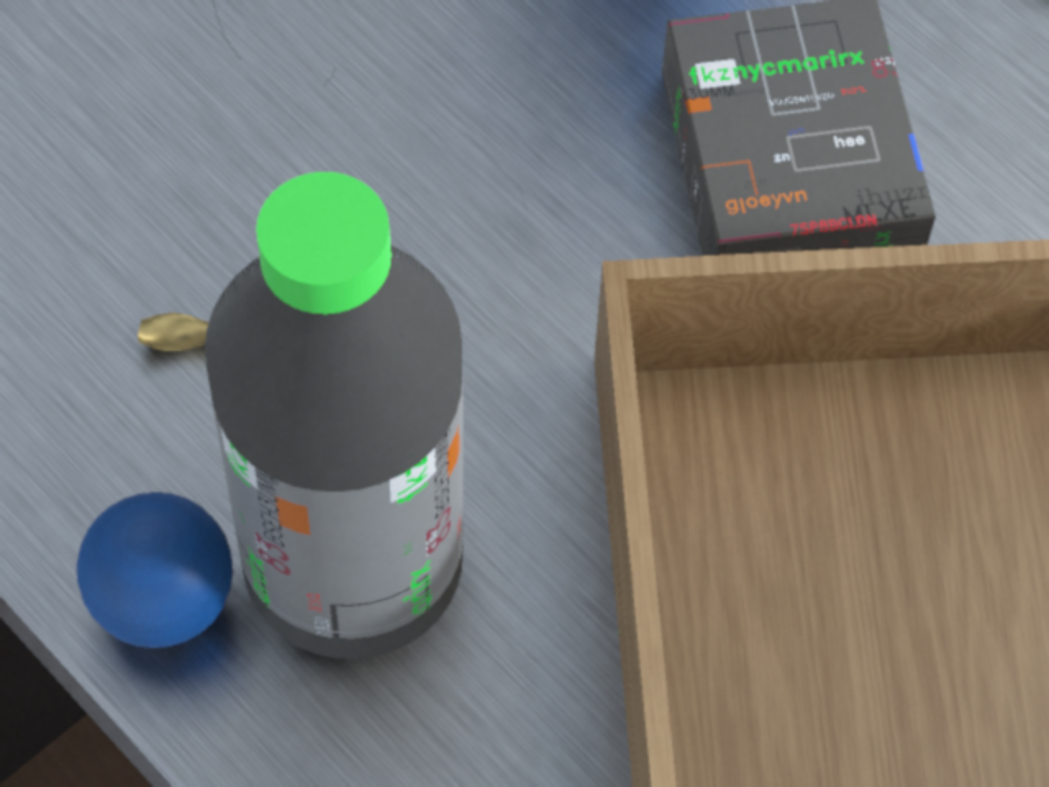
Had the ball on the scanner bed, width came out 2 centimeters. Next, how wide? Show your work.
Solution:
Real span ≈ 2.0 cm (given)
So the width is 2.0 cm.
